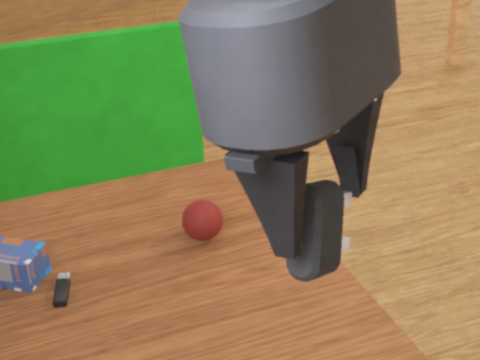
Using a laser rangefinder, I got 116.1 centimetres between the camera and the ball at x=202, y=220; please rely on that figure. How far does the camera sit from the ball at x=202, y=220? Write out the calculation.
Distance from the camera ≈ 116.1 cm (from the question)
No estimate is needed, so the answer is 116.1 cm.
